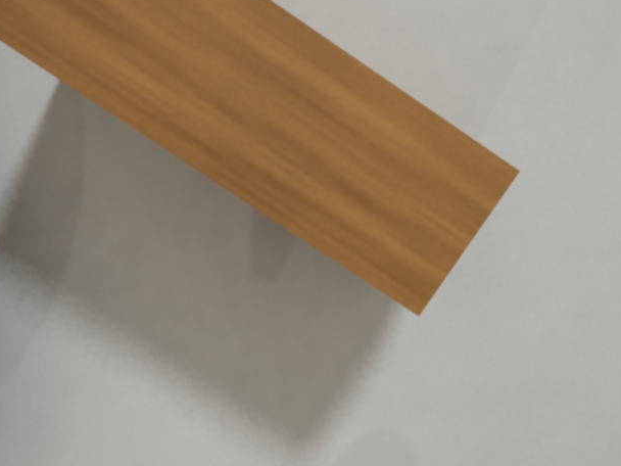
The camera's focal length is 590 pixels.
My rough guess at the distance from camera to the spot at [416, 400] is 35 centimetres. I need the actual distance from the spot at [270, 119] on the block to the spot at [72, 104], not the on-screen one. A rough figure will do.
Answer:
5 centimetres
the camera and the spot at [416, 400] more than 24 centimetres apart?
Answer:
no
